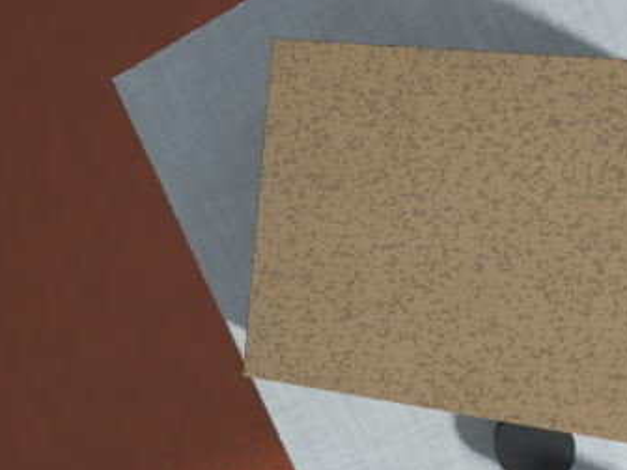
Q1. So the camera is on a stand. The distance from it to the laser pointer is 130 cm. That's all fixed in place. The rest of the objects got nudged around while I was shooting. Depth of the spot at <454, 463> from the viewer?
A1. 45.2 cm.

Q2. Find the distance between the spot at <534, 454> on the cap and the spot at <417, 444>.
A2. 7.6 cm.

